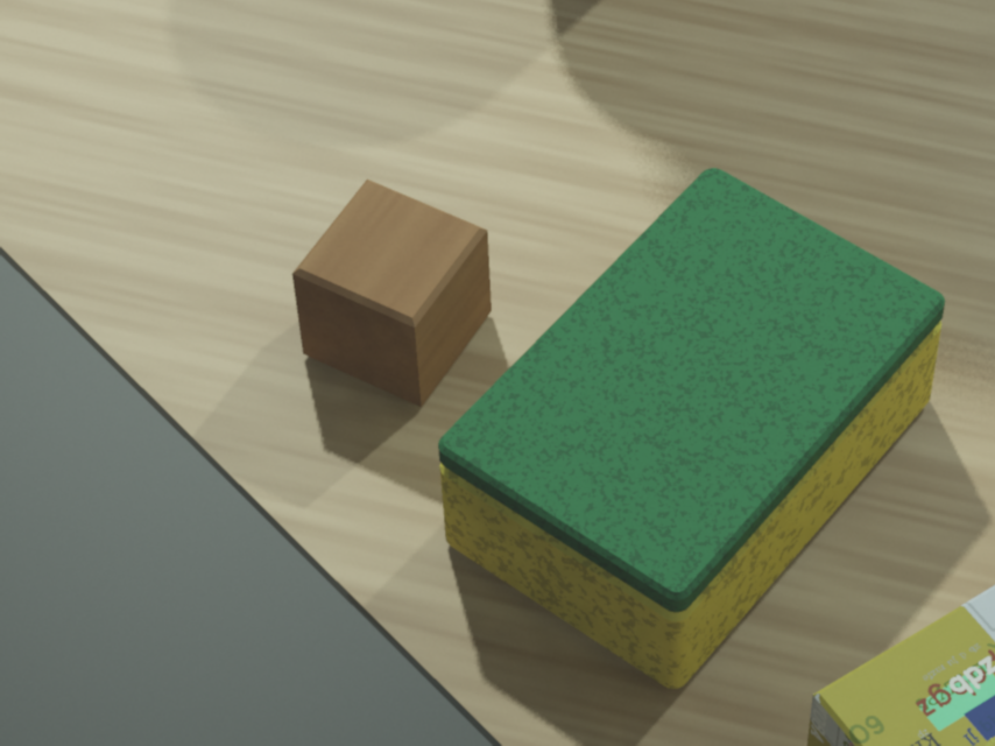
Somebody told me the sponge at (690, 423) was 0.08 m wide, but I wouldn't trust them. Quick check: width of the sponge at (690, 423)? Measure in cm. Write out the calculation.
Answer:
Distance ≈ 53.1 cm
Edge pixels: (568, 309), (819, 526)
Size in the image = √((819 − 568)² + (526 − 309)²) = 332 px
Focal length ≈ 2810 px
Physical size = distance × size in the image / focal length = 53.1 × 332 / 2810 = 6.3 cm
